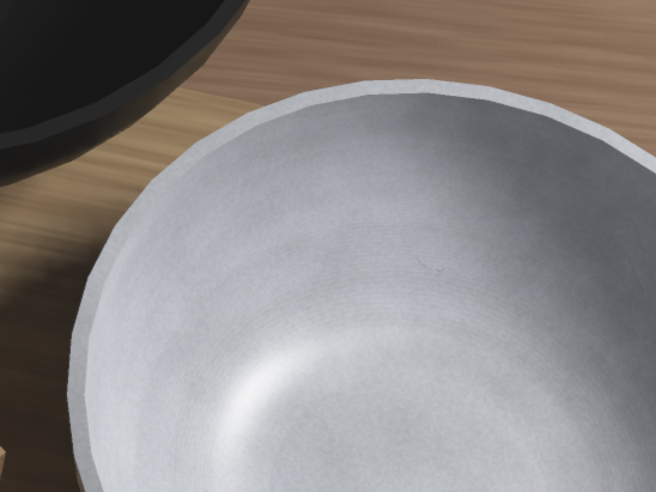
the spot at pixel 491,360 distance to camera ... 0.677 metres
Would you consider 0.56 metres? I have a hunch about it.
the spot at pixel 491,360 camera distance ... 0.677 metres
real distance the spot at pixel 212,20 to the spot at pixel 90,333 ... 0.061 metres
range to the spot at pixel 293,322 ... 0.671 metres
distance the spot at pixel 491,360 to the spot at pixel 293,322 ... 0.038 metres
